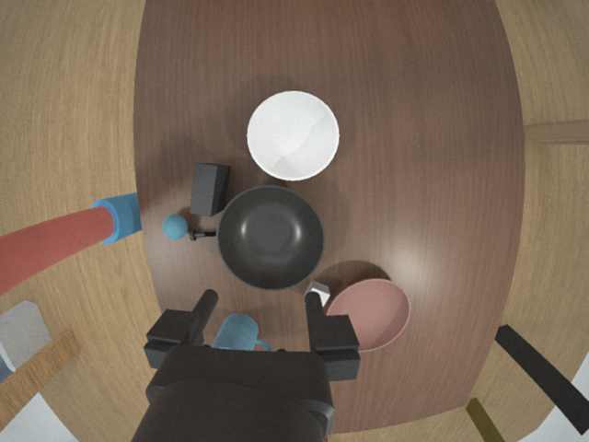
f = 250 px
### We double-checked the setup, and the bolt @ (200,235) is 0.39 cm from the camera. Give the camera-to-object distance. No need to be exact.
I think there's been a mix-up: it looks like 0.39 meters, not 0.39 cm.

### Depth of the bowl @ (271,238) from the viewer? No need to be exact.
0.4 meters

